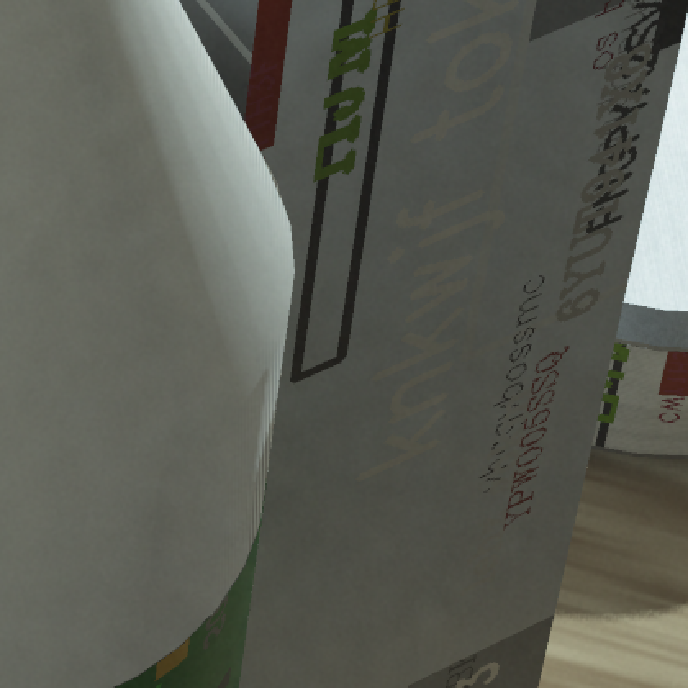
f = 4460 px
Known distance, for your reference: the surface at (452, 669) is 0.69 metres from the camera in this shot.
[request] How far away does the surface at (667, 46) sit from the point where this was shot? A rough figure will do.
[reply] Roughly 0.6 metres.
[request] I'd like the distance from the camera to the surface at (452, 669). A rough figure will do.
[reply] 0.69 metres.
